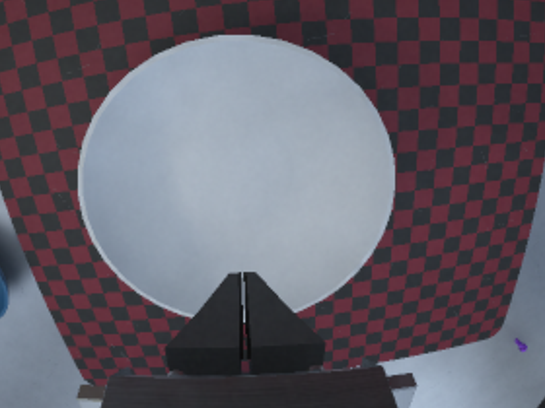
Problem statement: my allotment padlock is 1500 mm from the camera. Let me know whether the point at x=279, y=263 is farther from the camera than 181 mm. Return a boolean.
True
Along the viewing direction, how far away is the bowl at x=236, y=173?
~274 mm.
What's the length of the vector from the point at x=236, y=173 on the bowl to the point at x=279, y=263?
~69 mm.
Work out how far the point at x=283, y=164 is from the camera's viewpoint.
~274 mm.
